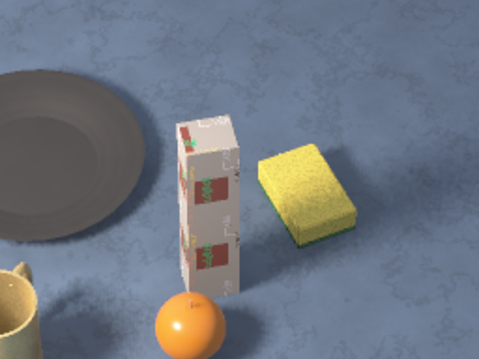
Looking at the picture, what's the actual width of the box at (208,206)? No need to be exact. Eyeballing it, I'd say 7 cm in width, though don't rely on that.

It measures about 5 cm.

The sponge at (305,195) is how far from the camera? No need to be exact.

Depth: 258 cm.

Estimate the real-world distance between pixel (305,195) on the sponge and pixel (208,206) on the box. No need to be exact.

Around 17 cm.

